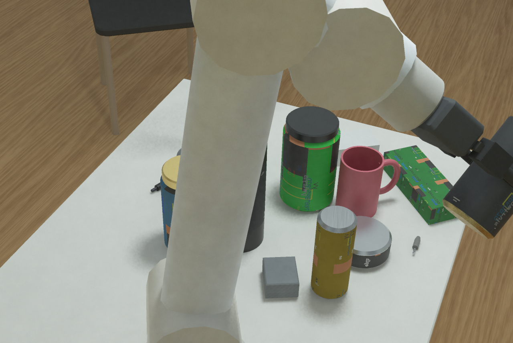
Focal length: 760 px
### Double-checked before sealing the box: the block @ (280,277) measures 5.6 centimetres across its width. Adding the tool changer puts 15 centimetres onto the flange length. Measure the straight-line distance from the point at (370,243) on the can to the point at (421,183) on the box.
19.9 centimetres.

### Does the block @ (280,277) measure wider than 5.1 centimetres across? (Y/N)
Y.

